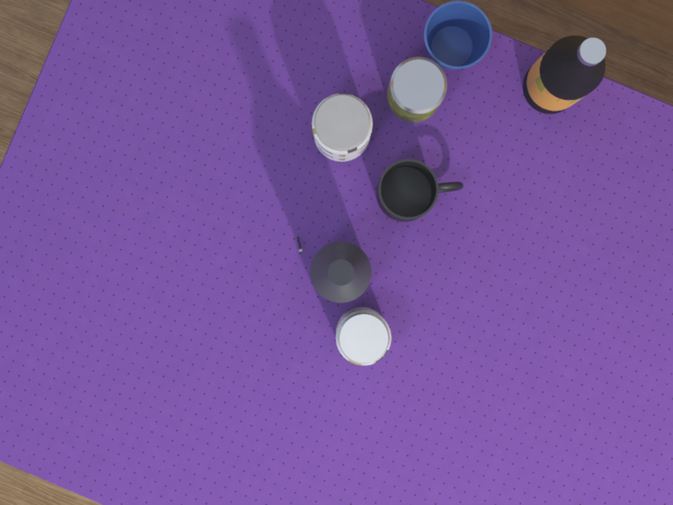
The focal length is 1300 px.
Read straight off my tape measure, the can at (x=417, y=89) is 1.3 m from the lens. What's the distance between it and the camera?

The stated value is 1.3 m.

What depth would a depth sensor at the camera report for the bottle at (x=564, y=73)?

The camera is 1.2 m from the bottle at (x=564, y=73).

